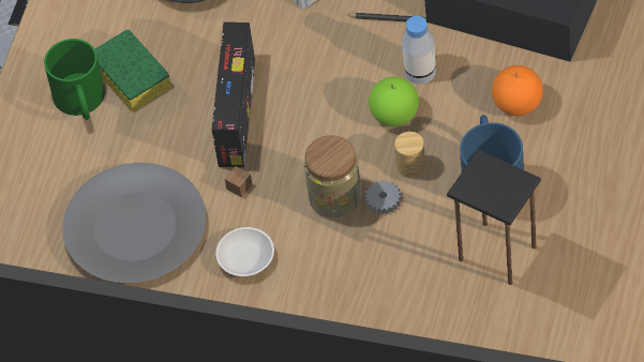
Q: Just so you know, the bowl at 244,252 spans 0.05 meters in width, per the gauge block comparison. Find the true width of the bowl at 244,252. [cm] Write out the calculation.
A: Physical size ≈ 5.0 cm (given)
Answer: 5.0 cm
